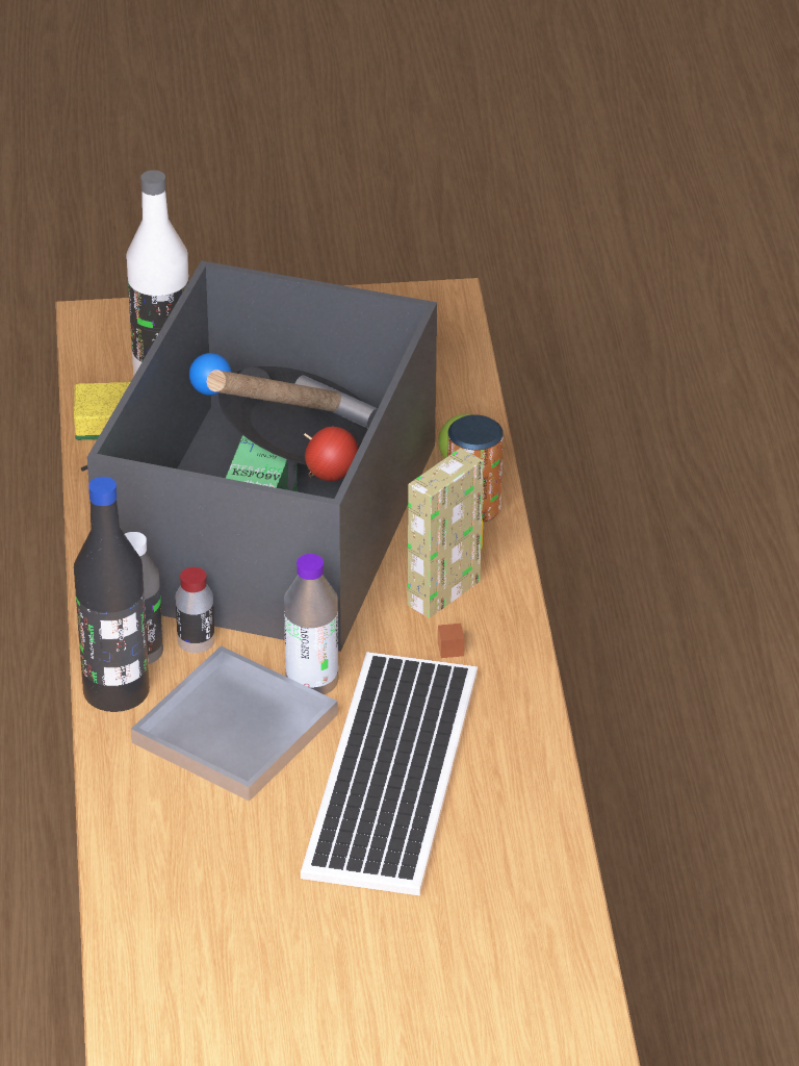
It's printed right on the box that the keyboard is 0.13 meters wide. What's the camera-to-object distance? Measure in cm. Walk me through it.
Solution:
Real size ≈ 13.0 cm (from the question)
Endpoints: (335, 758), (446, 787)
Apparent size = √((446 − 335)² + (787 − 758)²) = 115 px
Focal length ≈ 3340 px
Distance from the camera = focal length × real size / apparent size = 3340 × 13.0 / 115 = 377.6 cm
